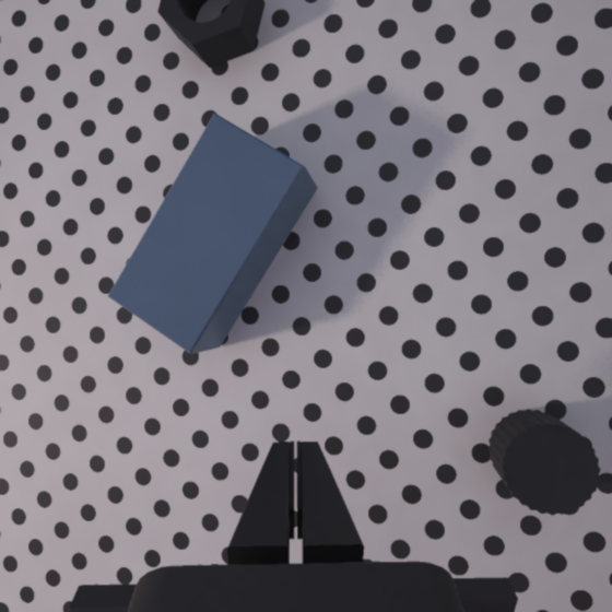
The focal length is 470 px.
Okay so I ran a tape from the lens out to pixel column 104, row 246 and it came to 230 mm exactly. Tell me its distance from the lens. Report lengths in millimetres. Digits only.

230

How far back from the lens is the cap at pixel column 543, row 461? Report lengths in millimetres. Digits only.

172

